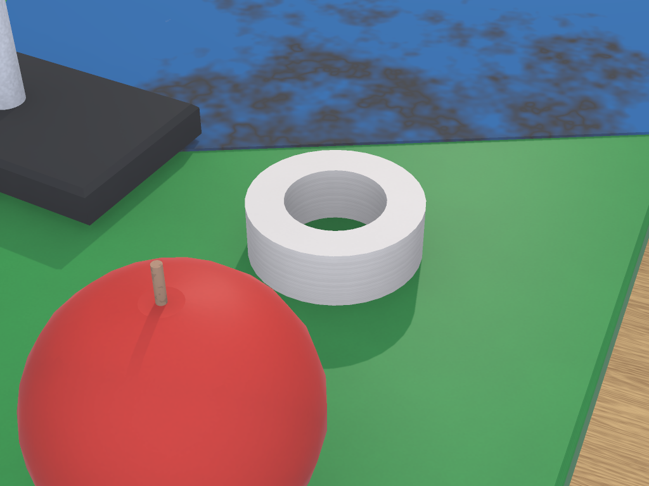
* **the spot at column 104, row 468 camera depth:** 20 centimetres
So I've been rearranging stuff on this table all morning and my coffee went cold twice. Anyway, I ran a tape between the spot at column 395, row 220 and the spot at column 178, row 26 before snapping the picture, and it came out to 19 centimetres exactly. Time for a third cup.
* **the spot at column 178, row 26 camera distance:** 45 centimetres
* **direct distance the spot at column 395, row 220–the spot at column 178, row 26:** 19 centimetres
